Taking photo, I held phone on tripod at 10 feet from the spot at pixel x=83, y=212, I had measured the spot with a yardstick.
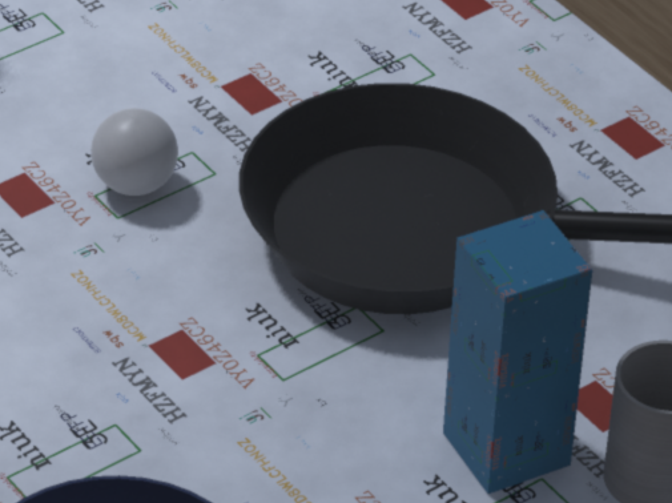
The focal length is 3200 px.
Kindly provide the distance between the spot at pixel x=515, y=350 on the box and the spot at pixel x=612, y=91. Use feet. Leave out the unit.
2
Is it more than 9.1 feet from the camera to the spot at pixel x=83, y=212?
yep
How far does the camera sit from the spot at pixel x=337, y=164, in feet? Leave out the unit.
10.2
